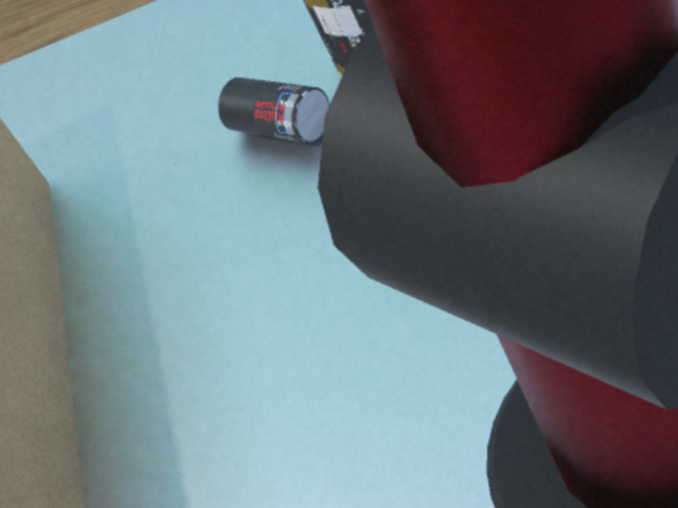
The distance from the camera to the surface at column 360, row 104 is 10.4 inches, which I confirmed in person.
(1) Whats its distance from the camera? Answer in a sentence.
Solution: That's 10.4 inches.
